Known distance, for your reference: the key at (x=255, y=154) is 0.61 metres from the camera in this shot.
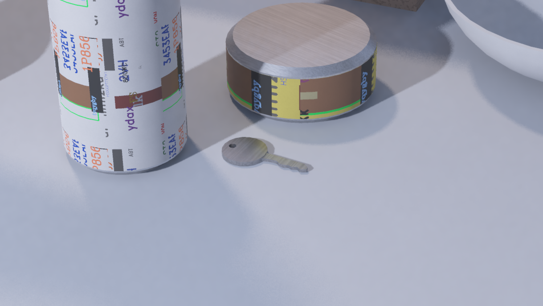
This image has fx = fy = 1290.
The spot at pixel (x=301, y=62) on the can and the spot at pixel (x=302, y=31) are 0.032 metres apart.
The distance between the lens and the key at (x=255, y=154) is 0.61 metres.
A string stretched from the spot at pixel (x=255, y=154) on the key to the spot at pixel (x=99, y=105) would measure 0.079 metres.
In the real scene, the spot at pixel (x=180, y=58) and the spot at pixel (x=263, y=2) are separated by 0.17 metres, point to point.
